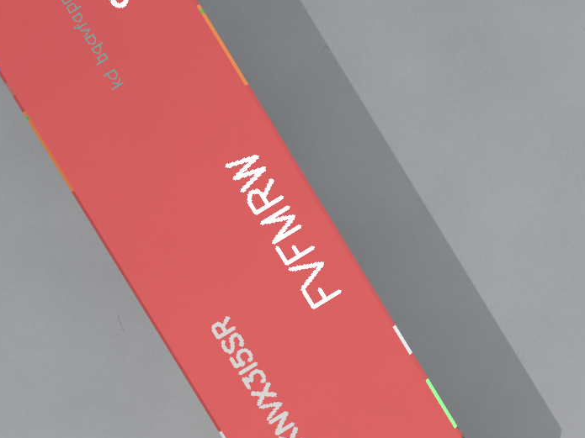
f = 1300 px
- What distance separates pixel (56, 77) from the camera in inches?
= 11.6
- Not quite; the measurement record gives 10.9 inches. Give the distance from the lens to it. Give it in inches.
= 10.9
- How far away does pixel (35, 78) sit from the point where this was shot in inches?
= 10.9
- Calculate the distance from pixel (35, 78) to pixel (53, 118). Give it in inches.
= 0.4
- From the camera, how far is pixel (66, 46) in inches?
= 10.9
